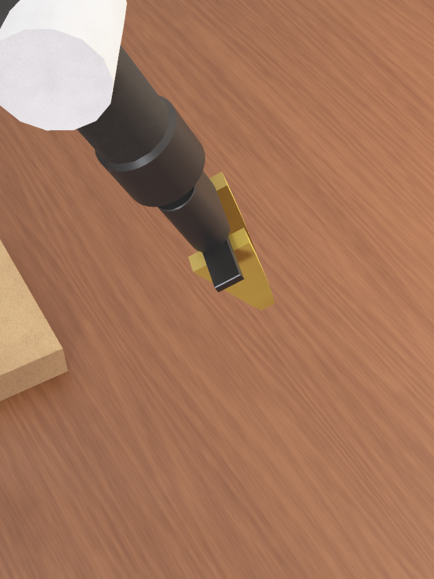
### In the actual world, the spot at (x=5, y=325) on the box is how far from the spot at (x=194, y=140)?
0.459 metres

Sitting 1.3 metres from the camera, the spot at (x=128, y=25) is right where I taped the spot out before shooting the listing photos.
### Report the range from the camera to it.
1.3 metres

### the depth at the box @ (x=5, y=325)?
0.931 metres

